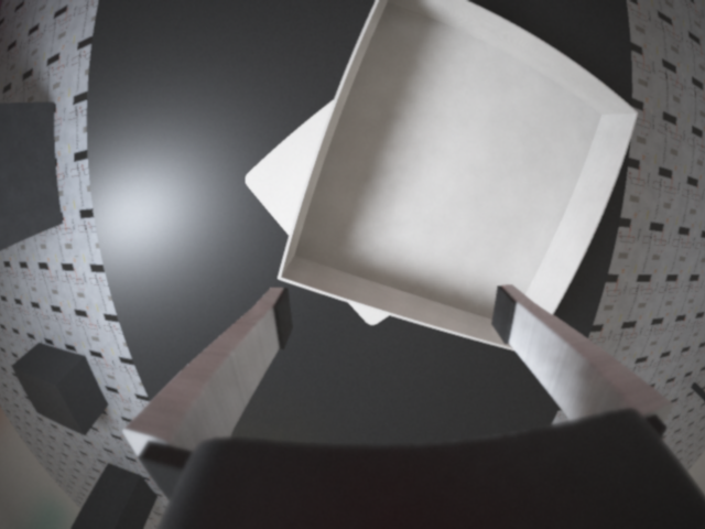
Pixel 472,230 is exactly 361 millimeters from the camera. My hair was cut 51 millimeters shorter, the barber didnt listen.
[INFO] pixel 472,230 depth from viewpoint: 361 millimeters.
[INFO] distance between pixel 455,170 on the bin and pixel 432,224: 67 millimeters.
